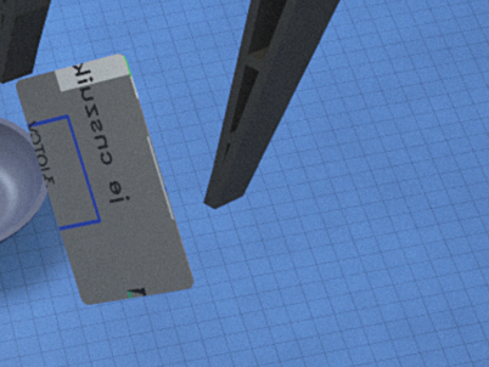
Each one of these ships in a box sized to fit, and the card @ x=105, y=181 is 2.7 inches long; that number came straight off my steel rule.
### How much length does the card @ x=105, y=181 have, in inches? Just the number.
2.7

